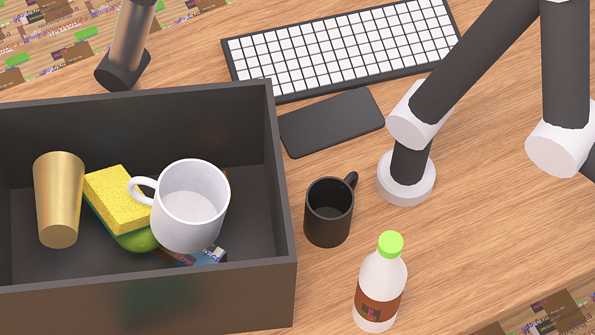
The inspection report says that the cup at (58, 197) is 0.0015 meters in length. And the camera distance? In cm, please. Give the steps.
0.0015 meters can't be right, so I'll go by the picture.
Physical size: about 12.4 cm
Edge pixels: (57, 151), (66, 247)
Size in pixels = sqrt((66 - 57)^2 + (247 - 151)^2) = 96 px
Focal length: about 1210 px
Distance from the camera = focal length * physical size / size in pixels = 1210 * 12.4 / 96 = 156.3 cm
